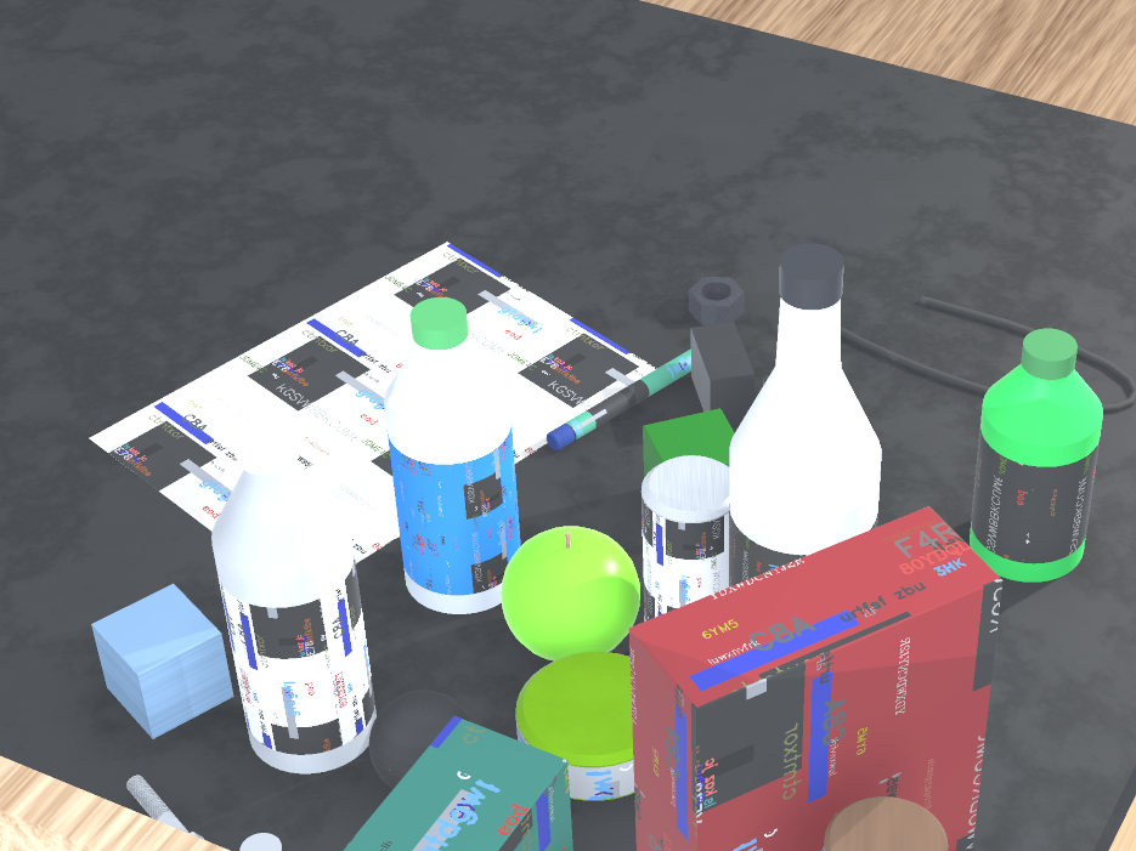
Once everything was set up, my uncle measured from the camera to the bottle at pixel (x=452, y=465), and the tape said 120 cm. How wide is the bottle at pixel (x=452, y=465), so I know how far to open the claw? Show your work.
Depth = 120.0 cm (from the question)
Endpoints: (392, 462), (512, 448)
Size in the image = √((512 - 392)² + (462 - 448)²) = 121 px
Focal length ≈ 2360 px
Physical size = depth × size in the image / focal length = 120.0 × 121 / 2360 = 6.2 cm
